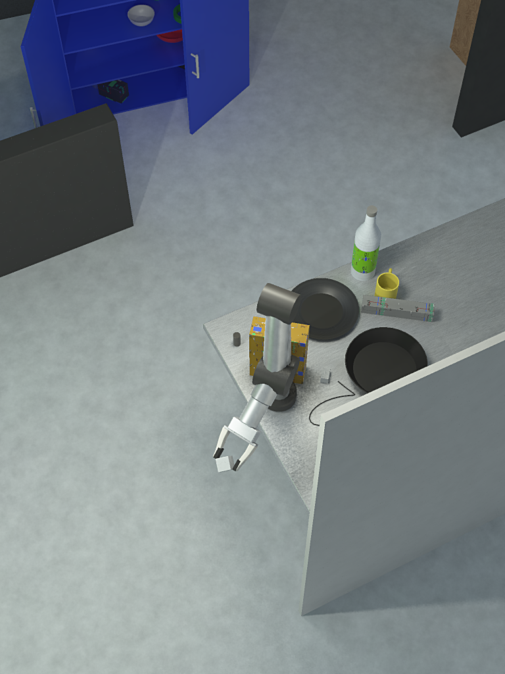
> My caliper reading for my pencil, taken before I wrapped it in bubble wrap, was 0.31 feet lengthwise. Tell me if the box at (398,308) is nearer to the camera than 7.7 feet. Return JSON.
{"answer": false}
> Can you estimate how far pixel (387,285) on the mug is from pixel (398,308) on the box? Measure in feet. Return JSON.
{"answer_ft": 0.4}
